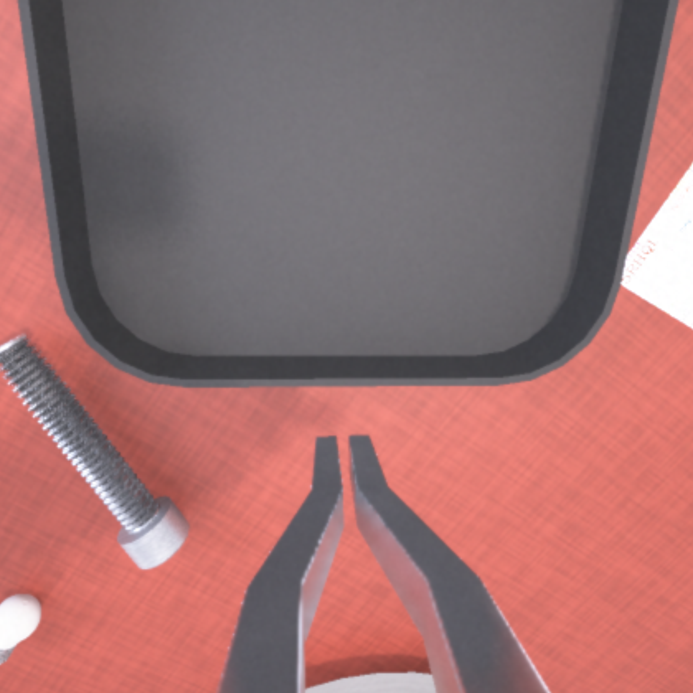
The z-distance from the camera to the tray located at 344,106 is 20.9 cm.
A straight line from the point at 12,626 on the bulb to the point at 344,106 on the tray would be 31 cm long.
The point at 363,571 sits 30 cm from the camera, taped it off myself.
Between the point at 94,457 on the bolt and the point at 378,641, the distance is 21 cm.
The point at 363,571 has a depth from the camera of 30 cm.
